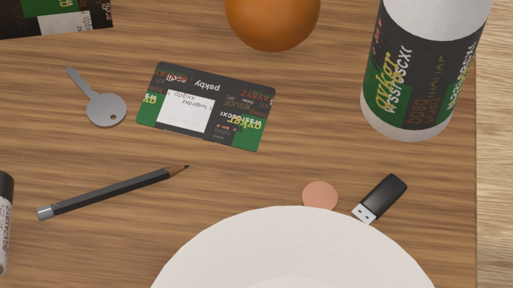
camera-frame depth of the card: 66.8 cm
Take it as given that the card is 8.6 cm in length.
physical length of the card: 8.6 cm
